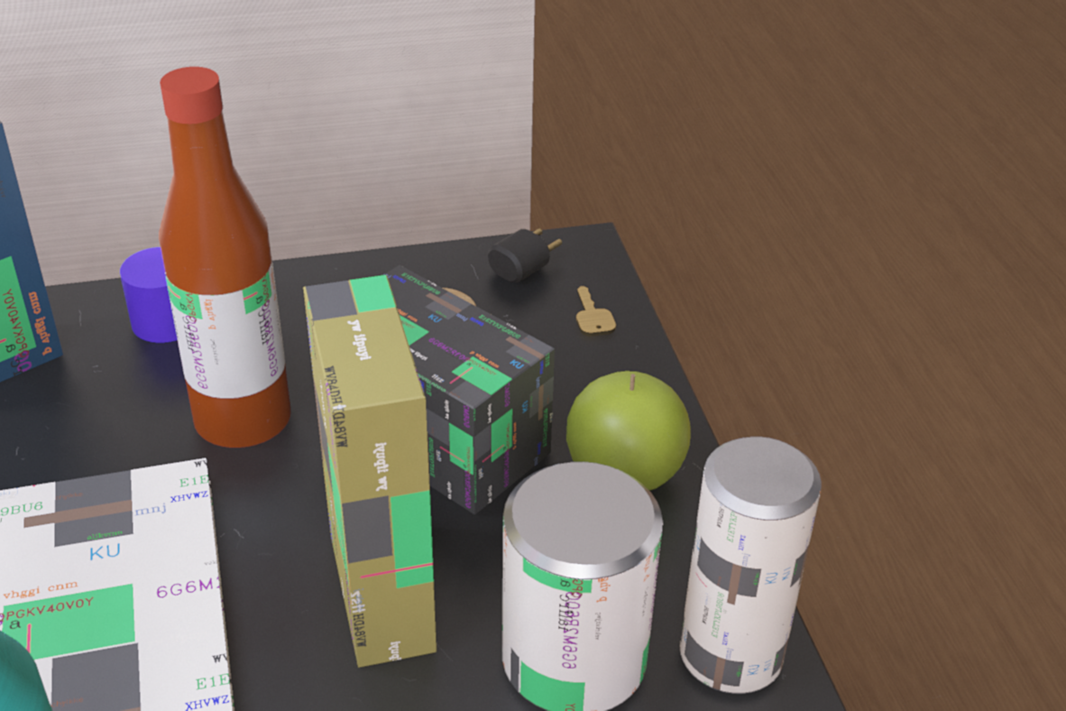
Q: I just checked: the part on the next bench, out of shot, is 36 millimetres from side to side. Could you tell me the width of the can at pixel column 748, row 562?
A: about 51 millimetres
